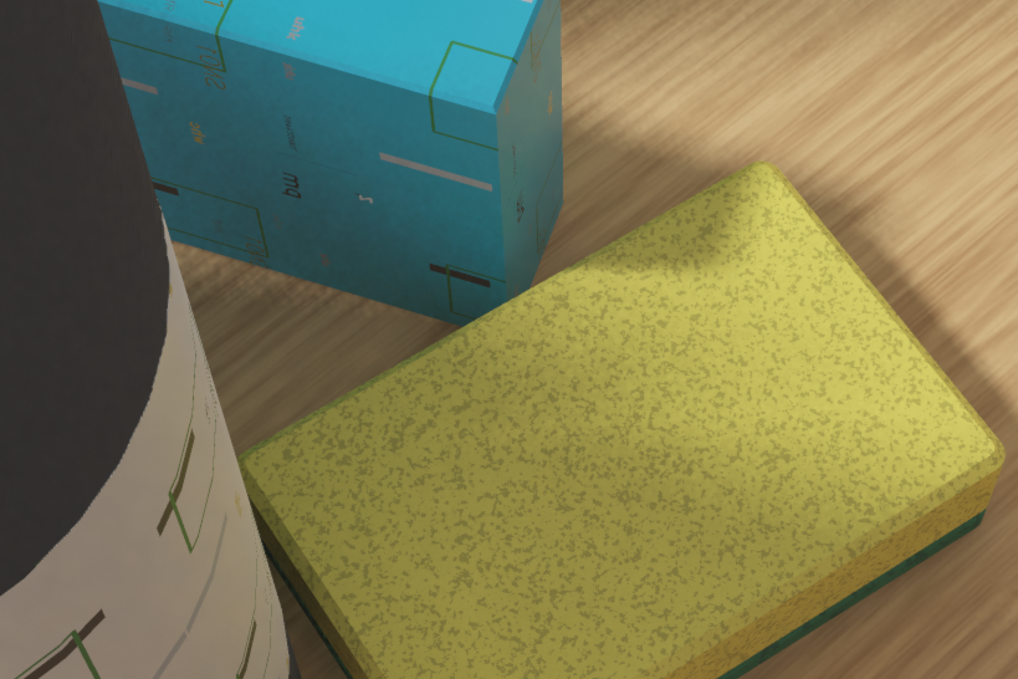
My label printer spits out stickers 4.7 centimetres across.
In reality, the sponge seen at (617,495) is 7.3 centimetres wide.
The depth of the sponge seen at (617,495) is 38.6 centimetres.
